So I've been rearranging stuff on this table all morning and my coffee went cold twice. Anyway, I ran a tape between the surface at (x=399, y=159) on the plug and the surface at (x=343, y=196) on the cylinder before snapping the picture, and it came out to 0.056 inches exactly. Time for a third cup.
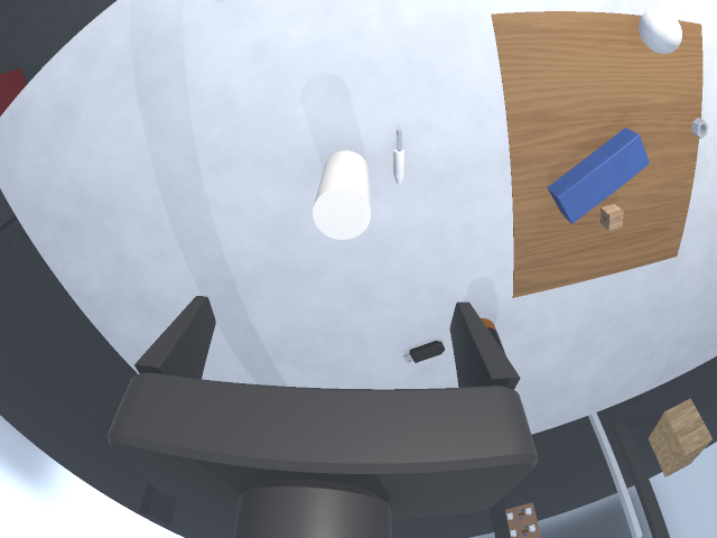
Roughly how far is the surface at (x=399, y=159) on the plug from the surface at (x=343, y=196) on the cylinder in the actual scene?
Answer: About 3.4 inches, going by the photo. Is 0.056 inches a typo?
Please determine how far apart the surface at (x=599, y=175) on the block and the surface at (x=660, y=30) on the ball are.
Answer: Approximately 5.9 inches.
